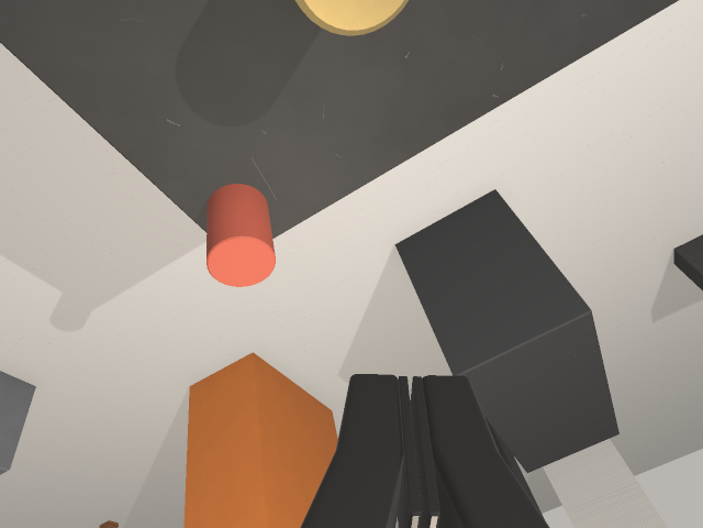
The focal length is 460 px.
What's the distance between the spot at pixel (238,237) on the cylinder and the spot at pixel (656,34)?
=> 129.8 cm.
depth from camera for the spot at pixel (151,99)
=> 36.8 cm.
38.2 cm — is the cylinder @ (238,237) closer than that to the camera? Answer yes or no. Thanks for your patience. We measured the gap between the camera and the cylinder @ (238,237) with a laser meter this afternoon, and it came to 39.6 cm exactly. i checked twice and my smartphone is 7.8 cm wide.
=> No.
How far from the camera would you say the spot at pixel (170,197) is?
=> 45.1 cm.
